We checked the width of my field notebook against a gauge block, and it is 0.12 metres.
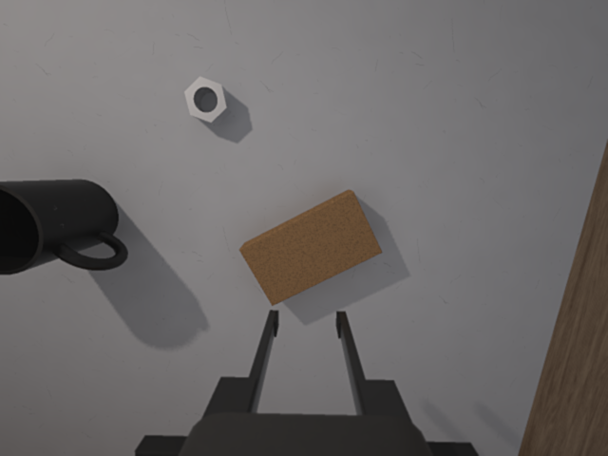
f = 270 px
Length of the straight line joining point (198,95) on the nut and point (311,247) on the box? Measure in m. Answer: 0.167 metres.
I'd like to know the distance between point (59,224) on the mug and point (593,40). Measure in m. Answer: 0.47 metres.
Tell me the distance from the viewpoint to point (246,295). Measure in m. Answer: 0.282 metres.
